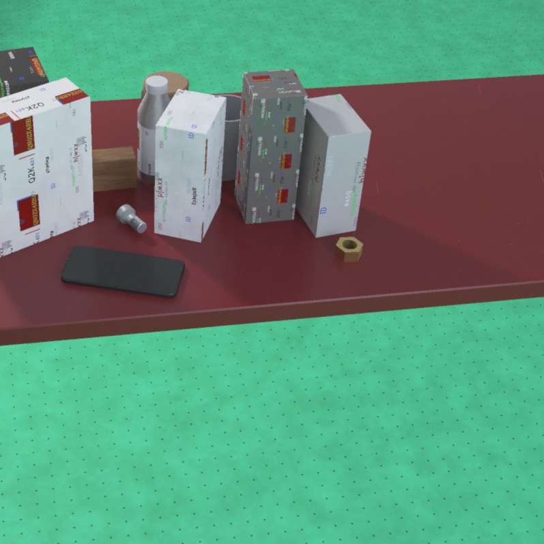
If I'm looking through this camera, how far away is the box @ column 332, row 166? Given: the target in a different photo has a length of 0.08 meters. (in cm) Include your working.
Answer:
True span ≈ 18.8 cm
Edges: (325, 235), (341, 95)
Span in pixels = sqrt((341 - 325)^2 + (235 - 95)^2) = 141 px
Focal length ≈ 1110 px
Distance from the camera = focal length * true span / span in pixels = 1110 * 18.8 / 141 = 148.0 cm
